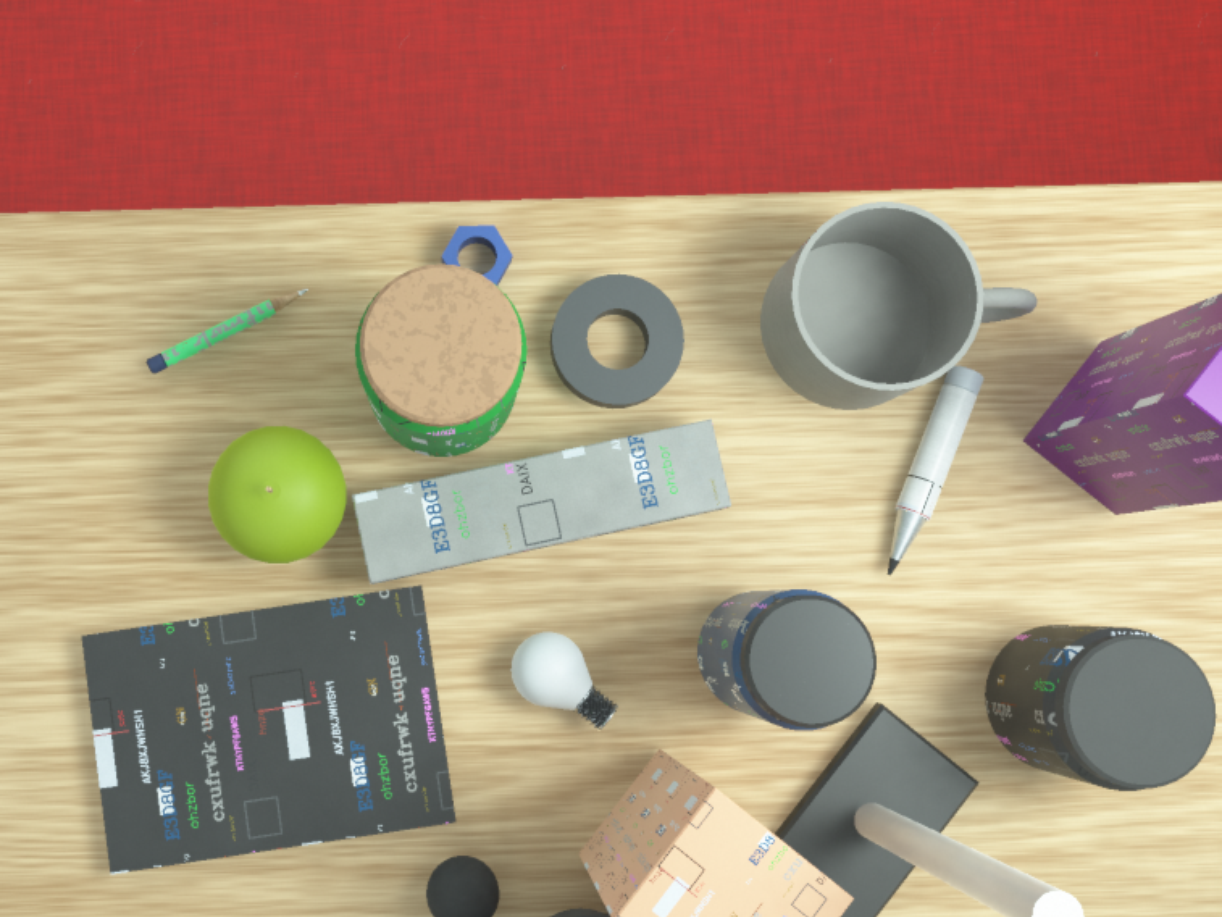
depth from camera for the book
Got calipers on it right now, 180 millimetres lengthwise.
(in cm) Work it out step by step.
Actual size = 18.0 cm (from the question)
Endpoints: (96, 755), (437, 704)
Size in the image = sqrt((437 - 96)^2 + (755 - 704)^2) = 345 px
Focal length ≈ 1670 px
Depth = focal length * actual size / size in the image = 1670 * 18.0 / 345 = 87.1 cm
